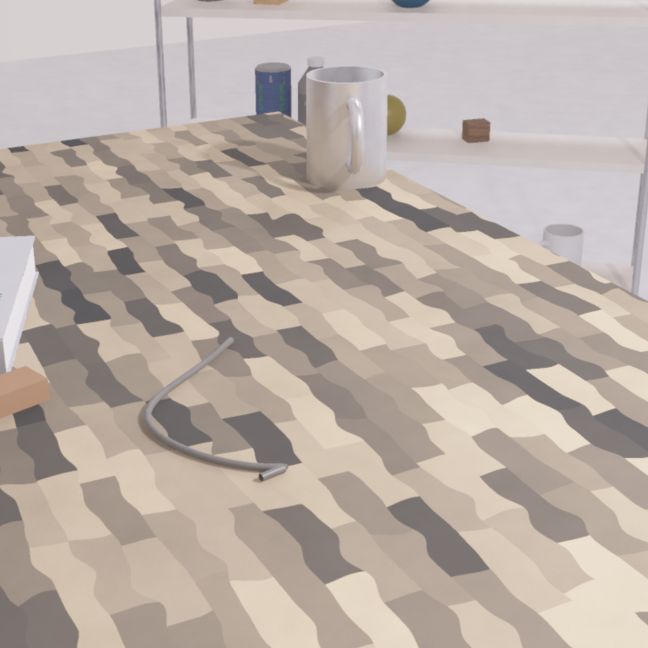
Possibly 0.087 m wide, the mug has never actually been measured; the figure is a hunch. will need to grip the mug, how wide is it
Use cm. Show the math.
Depth ≈ 98.7 cm
Opposite edges: (306, 127), (386, 127)
Apparent size = 386 - 306 = 80 px
Focal length ≈ 1230 px
Real size = depth * apparent size / focal length = 98.7 * 80 / 1230 = 6.4 cm
